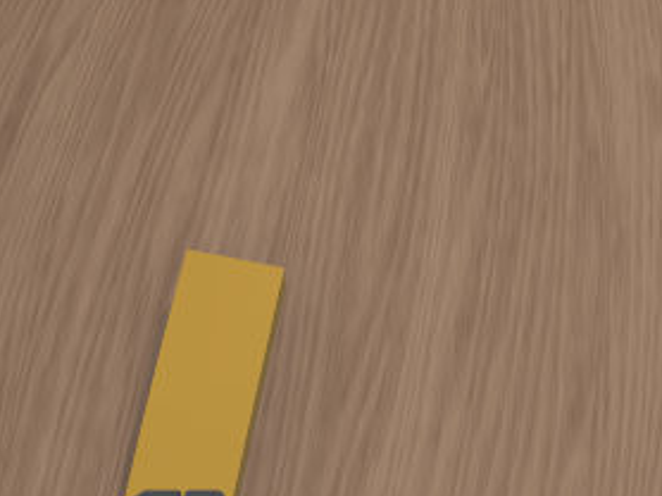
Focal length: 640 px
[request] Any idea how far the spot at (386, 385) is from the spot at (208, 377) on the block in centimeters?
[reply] From the spot at (208, 377) on the block to the spot at (386, 385) it is 6.3 cm.
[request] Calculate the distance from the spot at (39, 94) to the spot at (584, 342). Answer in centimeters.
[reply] Taking depth into account, the spot at (39, 94) and the spot at (584, 342) are 24.5 cm apart.
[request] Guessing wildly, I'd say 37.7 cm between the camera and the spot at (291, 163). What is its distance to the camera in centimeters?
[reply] The camera is separated from the spot at (291, 163) by 24.7 cm.
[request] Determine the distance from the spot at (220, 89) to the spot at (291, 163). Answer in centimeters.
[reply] The direct distance between the spot at (220, 89) and the spot at (291, 163) works out to 4.6 cm.
